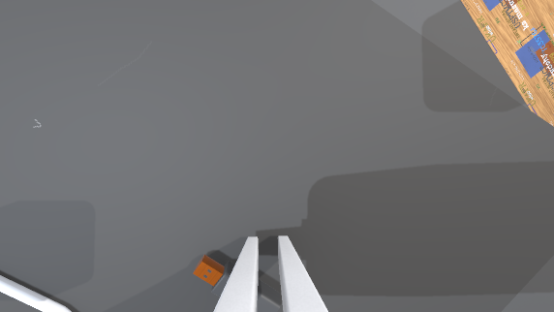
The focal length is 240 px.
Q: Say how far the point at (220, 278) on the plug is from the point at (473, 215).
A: 0.127 m
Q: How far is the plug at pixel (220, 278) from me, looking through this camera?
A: 0.109 m
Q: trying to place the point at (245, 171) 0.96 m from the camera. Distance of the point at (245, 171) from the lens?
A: 0.11 m
